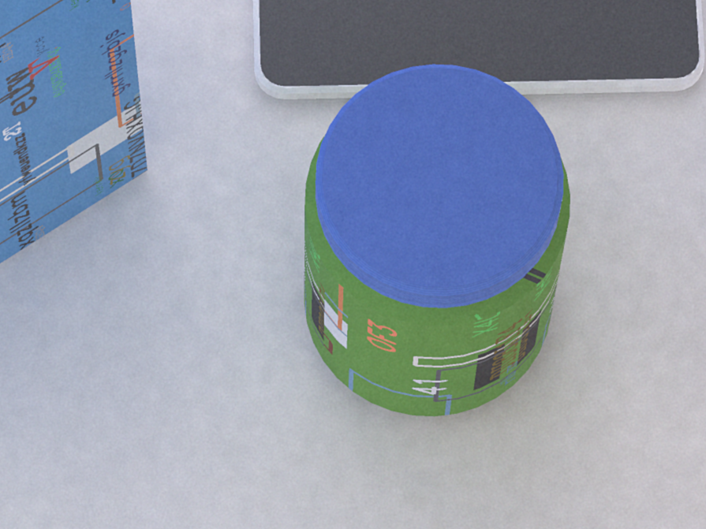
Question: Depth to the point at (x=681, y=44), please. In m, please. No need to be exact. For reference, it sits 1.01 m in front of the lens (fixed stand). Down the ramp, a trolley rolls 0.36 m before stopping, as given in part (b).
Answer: I'll go with the given 1.01 m.

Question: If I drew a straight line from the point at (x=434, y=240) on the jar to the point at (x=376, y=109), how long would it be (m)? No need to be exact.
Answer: I get 0.04 m.

